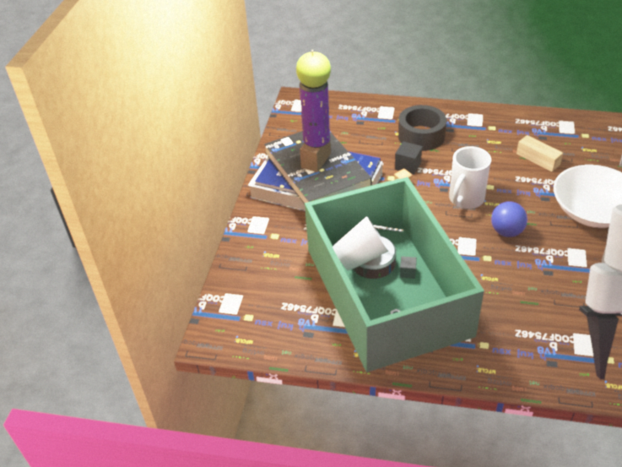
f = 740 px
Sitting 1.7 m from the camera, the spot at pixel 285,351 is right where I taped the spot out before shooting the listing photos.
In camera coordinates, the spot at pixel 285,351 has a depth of 1.7 m.
